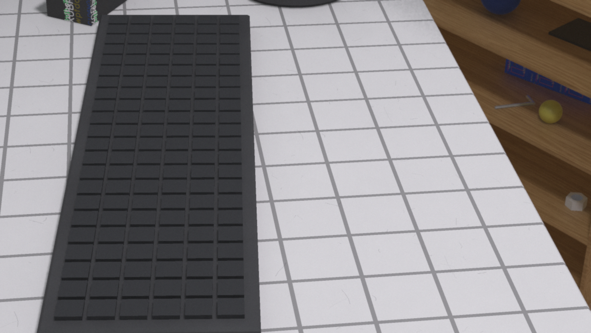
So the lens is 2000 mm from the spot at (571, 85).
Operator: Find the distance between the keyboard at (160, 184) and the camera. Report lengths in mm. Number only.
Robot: 863
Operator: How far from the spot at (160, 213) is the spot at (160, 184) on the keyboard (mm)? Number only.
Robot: 40
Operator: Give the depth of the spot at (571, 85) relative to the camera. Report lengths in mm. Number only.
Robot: 2000
